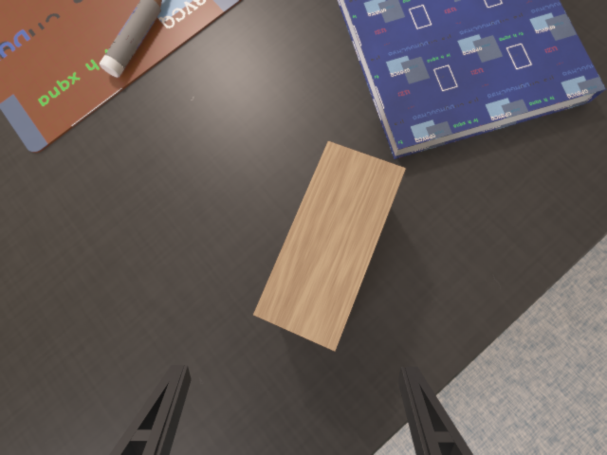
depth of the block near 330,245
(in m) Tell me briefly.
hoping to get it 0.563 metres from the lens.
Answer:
Roughly 0.202 metres from the viewpoint.
